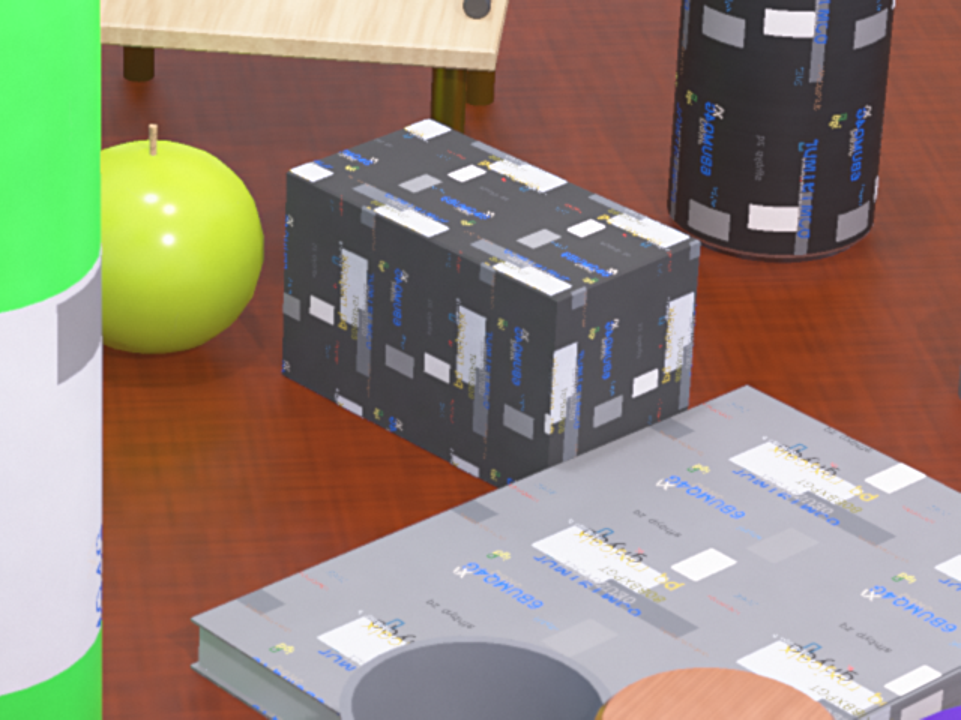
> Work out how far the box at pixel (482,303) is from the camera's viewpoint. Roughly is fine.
approx. 1.3 meters
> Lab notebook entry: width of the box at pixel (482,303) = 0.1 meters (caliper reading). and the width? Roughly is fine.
0.1 meters
